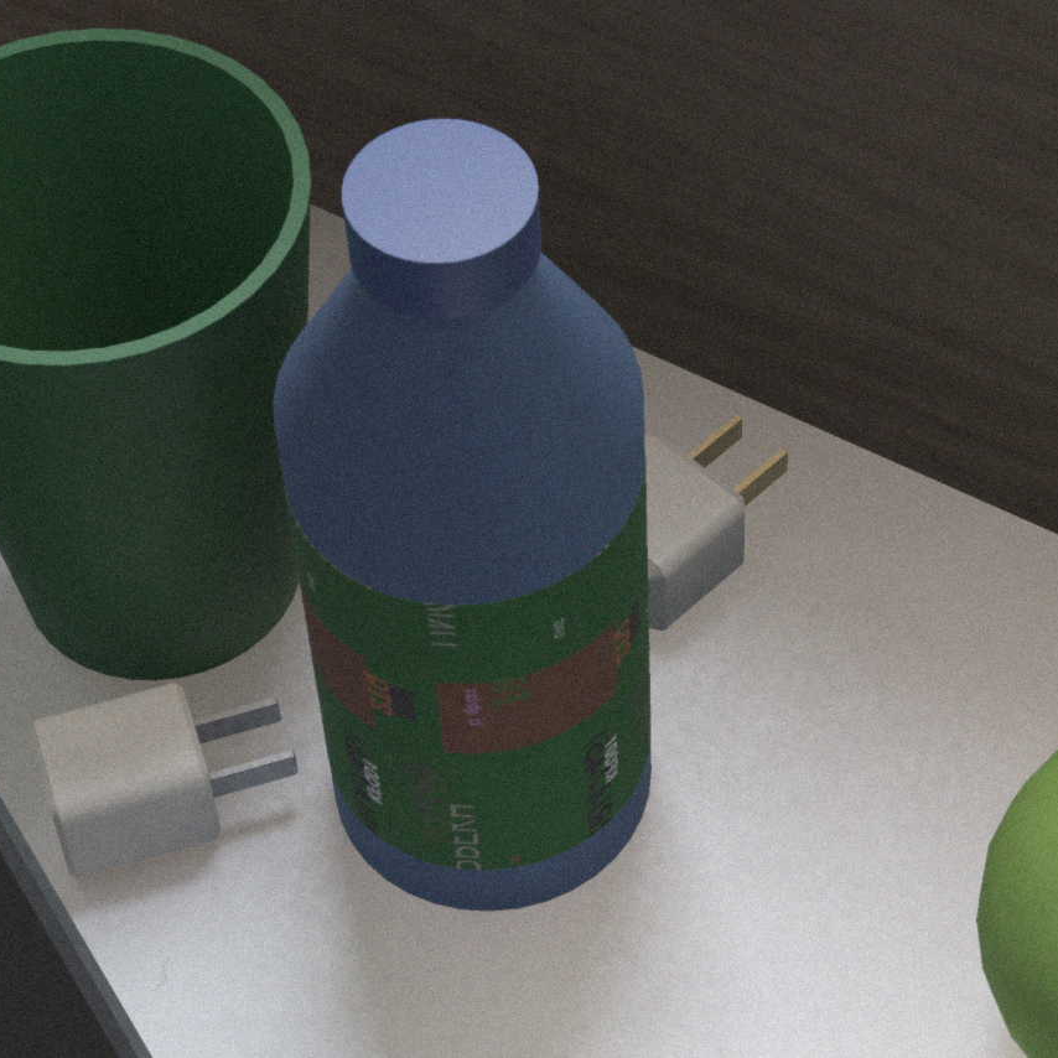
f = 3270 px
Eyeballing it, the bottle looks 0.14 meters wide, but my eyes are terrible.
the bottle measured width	0.06 meters
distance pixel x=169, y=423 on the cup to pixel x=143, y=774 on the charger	0.071 meters
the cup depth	0.569 meters
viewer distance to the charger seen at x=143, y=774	0.6 meters
